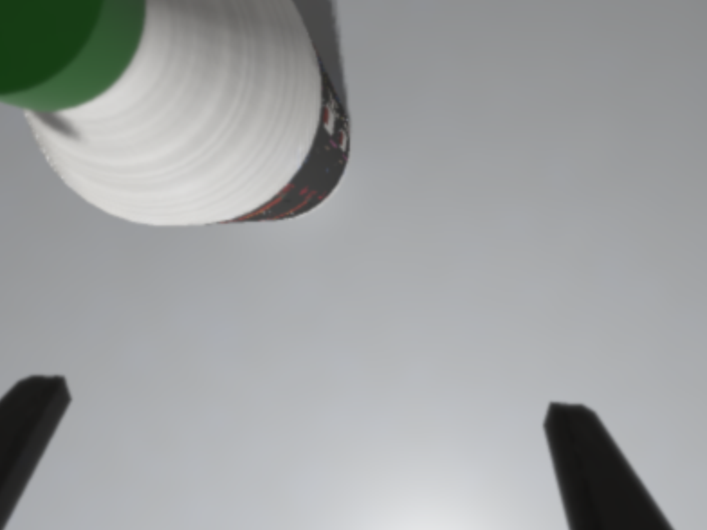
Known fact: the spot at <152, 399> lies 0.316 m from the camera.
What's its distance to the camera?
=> 0.316 m
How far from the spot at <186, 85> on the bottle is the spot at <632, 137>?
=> 0.235 m
